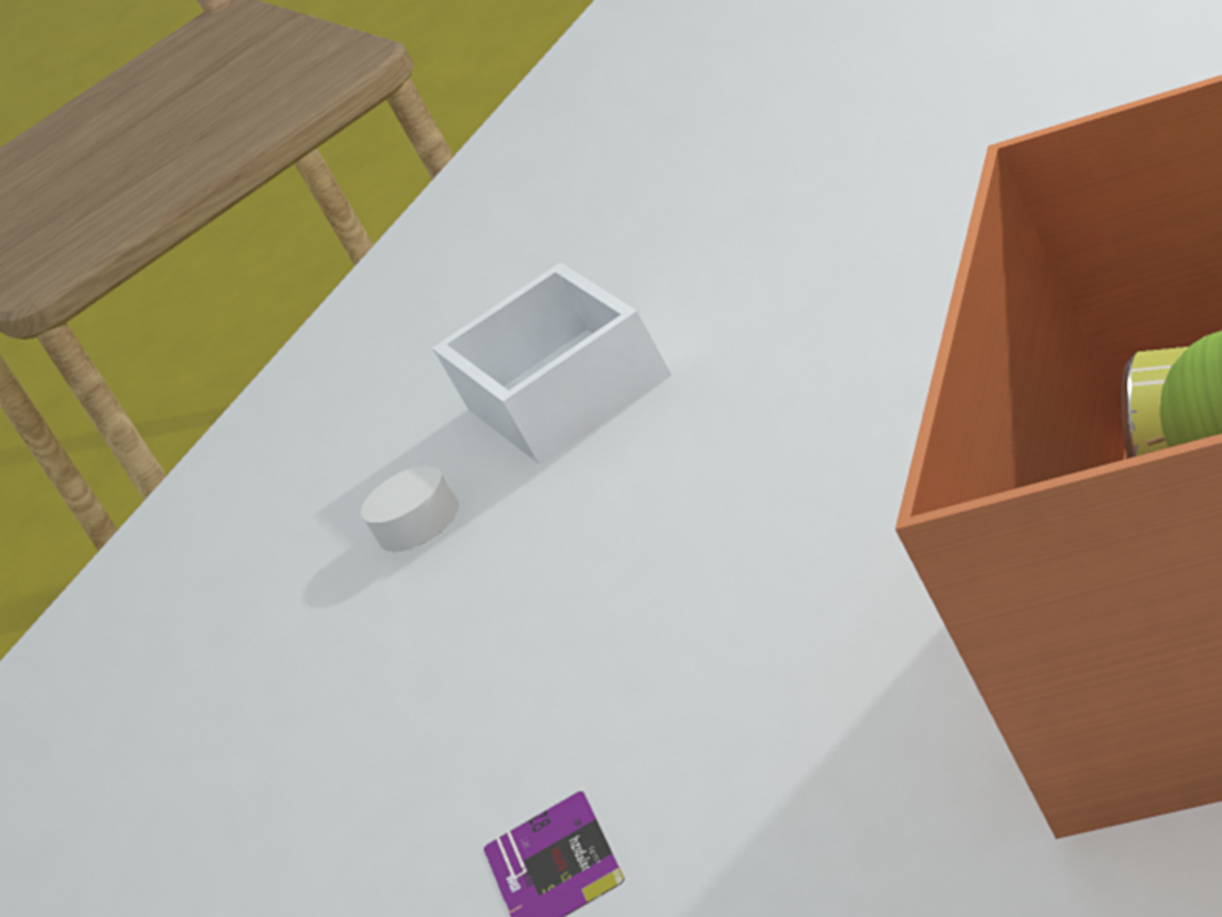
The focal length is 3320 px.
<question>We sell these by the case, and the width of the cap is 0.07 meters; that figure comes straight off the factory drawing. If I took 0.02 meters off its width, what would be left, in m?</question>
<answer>Going by the figure you gave, it's 0.05 meters.</answer>
